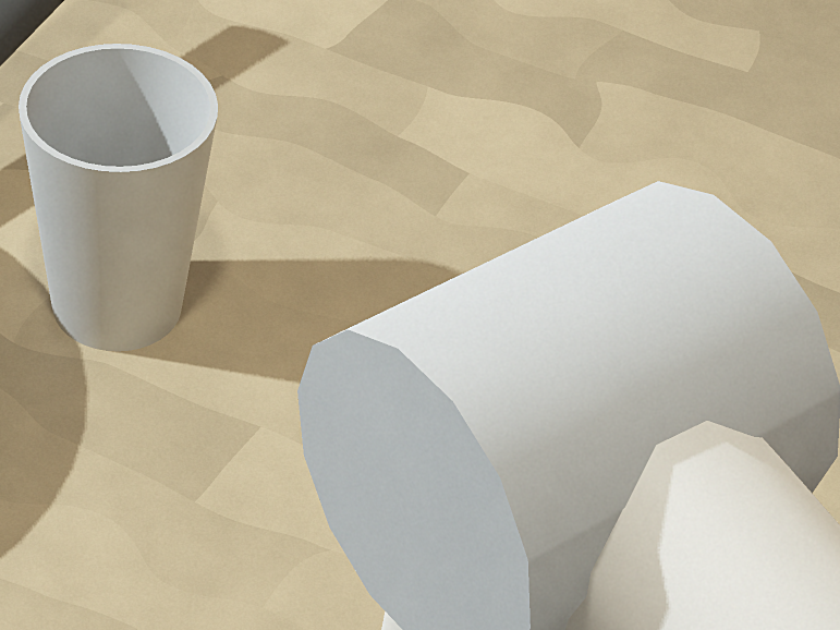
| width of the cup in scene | 7 centimeters |
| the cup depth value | 95 centimeters |
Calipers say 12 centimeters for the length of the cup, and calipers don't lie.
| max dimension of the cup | 12 centimeters |
